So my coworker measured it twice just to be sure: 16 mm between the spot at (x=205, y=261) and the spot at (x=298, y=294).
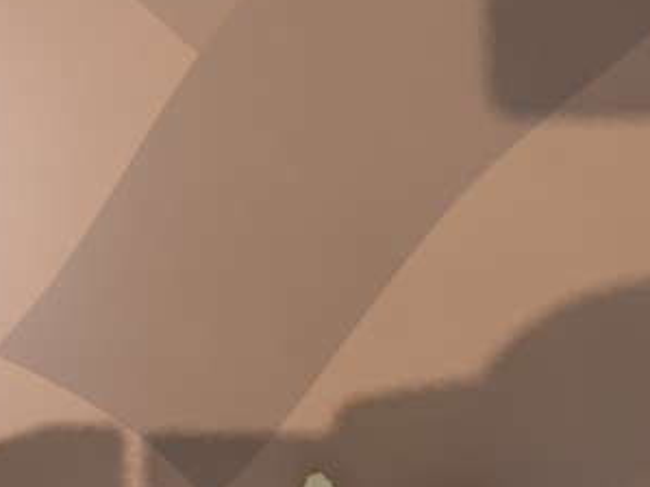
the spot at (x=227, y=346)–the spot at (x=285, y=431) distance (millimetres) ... 17
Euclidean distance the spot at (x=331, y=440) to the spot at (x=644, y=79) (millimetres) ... 76
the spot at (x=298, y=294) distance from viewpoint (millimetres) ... 131
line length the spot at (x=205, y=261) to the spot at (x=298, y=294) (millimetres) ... 16
